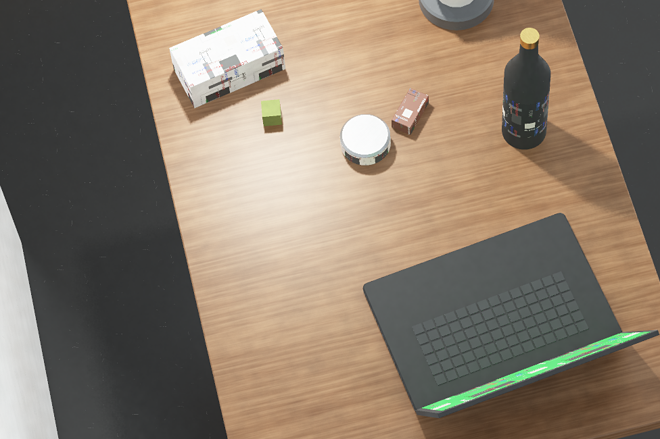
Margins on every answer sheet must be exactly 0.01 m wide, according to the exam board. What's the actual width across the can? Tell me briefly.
Approximately 0.08 m.

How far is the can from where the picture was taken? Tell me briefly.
Approximately 3.7 m.

